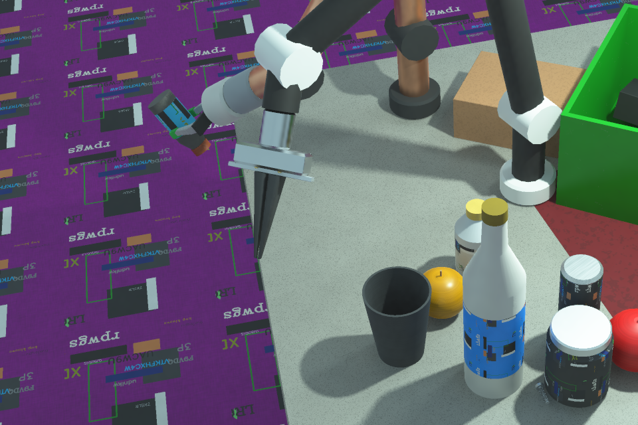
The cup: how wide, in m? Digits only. 0.08
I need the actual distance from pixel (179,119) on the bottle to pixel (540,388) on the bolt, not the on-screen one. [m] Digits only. 0.69
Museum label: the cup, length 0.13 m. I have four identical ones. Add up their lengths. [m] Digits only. 0.52
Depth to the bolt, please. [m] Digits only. 1.49
